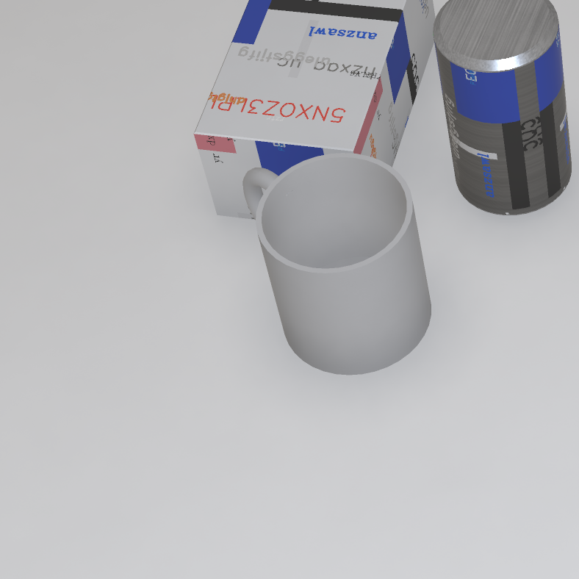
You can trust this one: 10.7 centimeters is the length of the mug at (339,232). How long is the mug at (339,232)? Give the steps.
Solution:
Actual size ≈ 10.7 cm, as given
There's nothing to calculate: the length is 10.7 cm.
